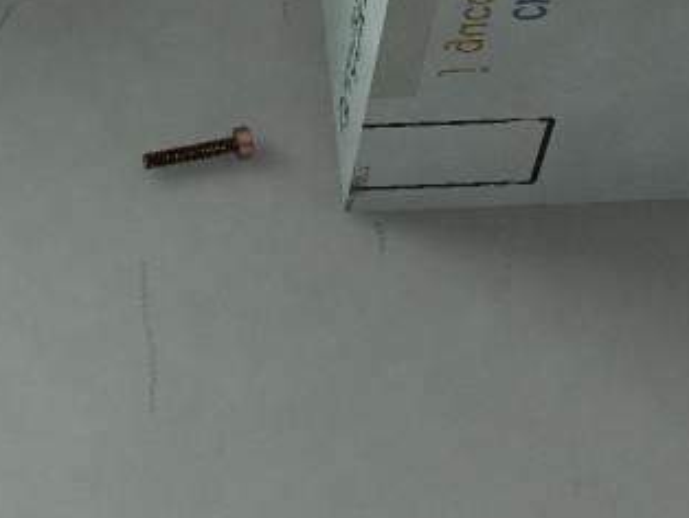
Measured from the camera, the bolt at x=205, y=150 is 21.6 in away.
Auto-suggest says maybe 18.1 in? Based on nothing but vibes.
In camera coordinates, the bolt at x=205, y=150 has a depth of 21.6 in.
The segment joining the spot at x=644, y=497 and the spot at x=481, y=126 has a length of 2.6 in.
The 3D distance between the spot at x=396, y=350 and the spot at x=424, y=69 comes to 2.2 in.
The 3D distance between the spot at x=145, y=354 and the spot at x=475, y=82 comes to 2.9 in.
